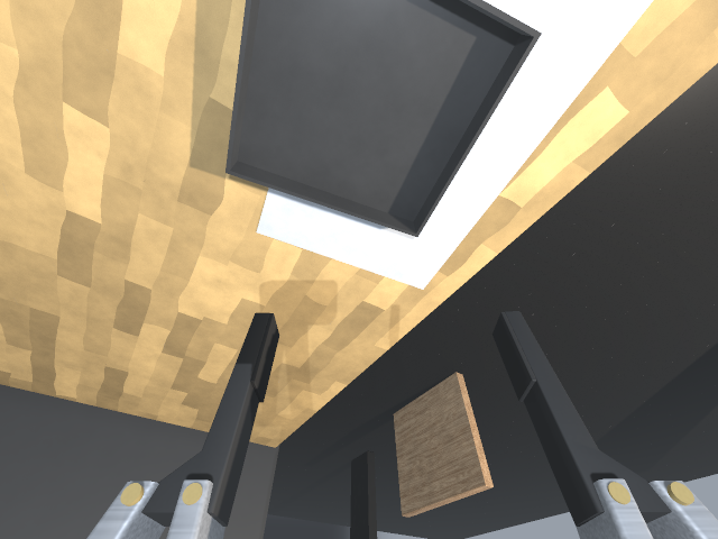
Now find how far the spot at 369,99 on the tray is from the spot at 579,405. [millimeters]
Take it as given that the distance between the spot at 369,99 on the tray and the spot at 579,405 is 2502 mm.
2502
